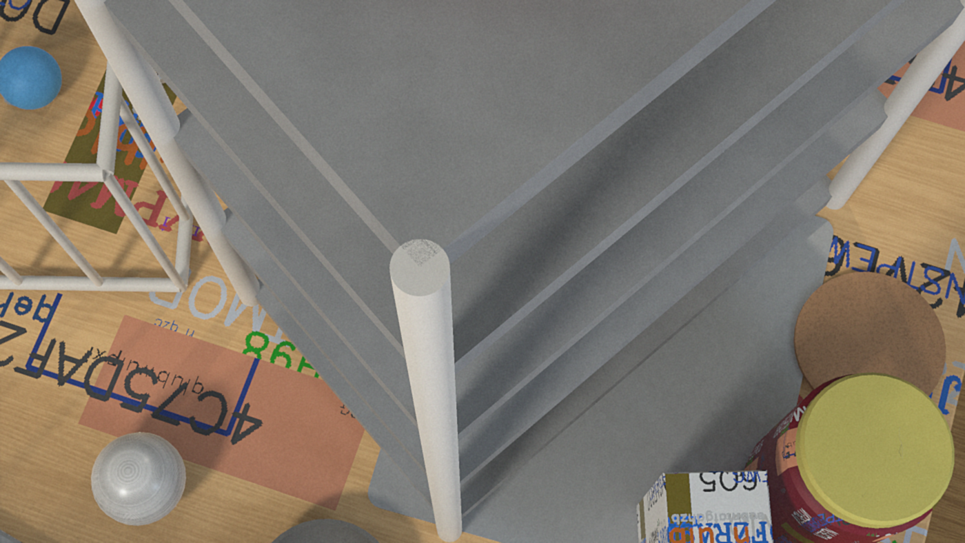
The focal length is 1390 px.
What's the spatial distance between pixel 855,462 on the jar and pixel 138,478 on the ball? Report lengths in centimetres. About 41.4 centimeters
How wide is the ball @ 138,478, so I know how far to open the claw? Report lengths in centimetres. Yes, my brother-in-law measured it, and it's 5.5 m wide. It looks closer to 5.5 centimeters, so I'd double-check that 5.5 m.
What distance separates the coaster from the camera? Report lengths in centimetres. About 91.2 centimeters
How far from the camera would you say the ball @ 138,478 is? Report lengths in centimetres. About 82.9 centimeters
